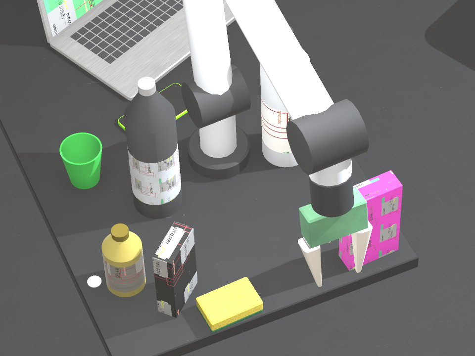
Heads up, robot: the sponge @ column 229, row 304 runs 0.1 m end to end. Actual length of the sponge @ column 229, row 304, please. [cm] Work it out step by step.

Physical span = 10.0 cm (as stated)
So the length is 10.0 cm.
